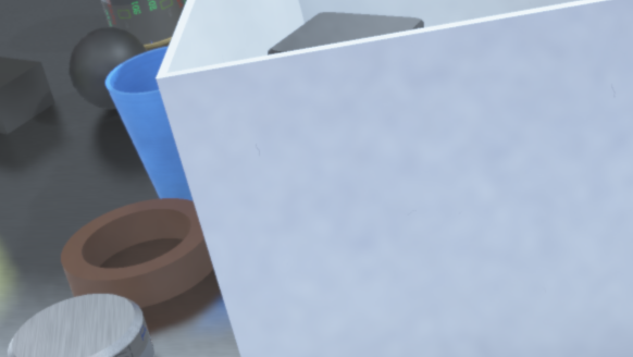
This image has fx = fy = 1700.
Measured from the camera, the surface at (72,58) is 138.8 centimeters away.
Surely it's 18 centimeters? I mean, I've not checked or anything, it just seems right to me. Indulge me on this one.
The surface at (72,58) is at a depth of 138.8 centimeters.
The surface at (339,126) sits 87.1 centimeters from the camera.
